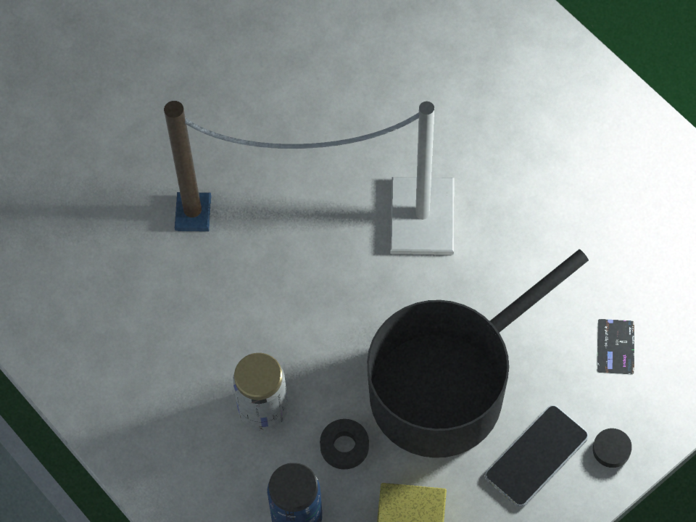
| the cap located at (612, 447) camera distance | 2.82m |
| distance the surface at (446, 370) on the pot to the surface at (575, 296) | 0.23m |
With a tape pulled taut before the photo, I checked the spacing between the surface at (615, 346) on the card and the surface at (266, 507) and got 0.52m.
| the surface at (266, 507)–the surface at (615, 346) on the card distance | 0.52m |
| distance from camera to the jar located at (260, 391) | 2.52m |
